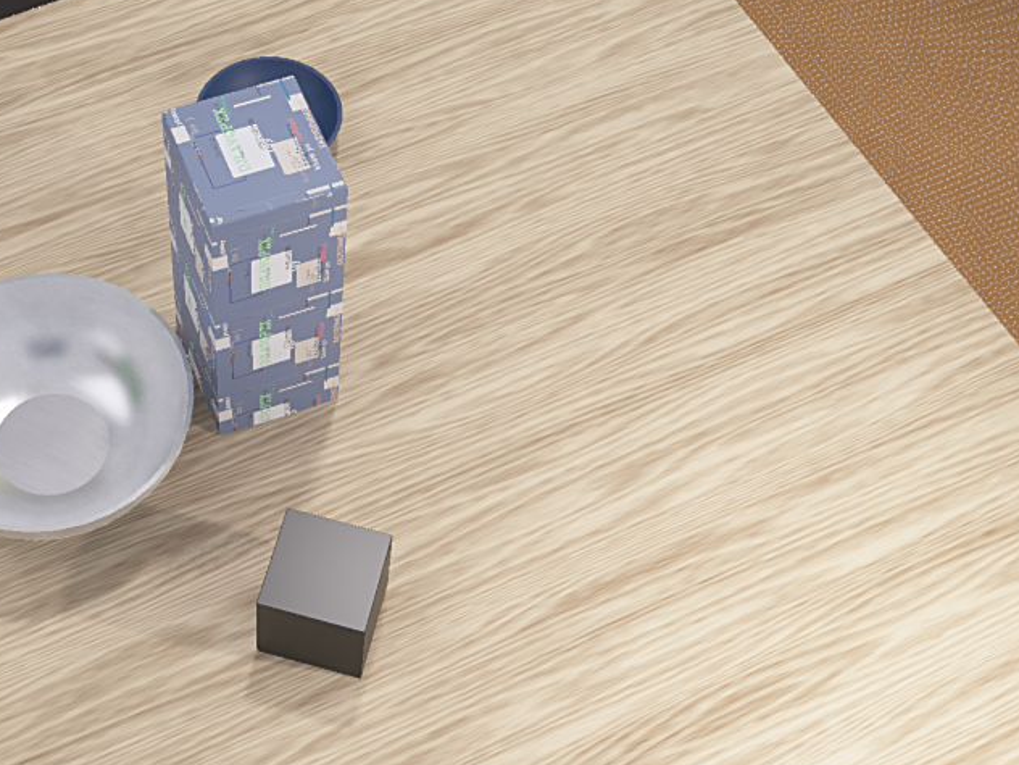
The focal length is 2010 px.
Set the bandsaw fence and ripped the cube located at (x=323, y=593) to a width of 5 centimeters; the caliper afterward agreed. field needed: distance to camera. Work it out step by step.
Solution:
True size = 5.0 cm (your figure)
Opposite edges: (265, 576), (379, 607)
Size in the image = √((379 - 265)² + (607 - 576)²) = 118 px
Depth = focal length · true size / size in the image = 2010 · 5.0 / 118 = 85.2 cm
